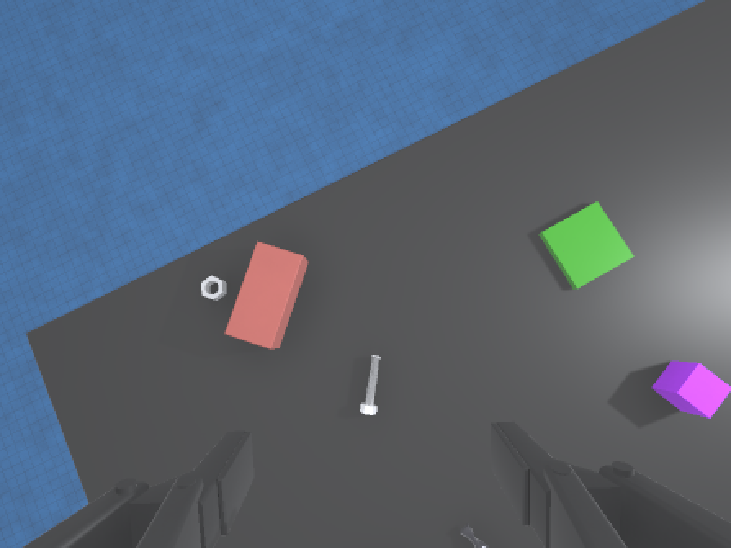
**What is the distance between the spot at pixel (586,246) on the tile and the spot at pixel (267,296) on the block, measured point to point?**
28.4 centimeters.

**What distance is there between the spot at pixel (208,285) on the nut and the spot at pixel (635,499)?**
34.8 centimeters.

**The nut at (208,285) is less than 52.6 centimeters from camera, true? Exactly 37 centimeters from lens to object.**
Yes.

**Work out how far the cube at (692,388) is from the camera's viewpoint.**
32.1 centimeters.

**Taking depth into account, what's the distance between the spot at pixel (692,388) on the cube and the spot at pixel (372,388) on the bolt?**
25.5 centimeters.

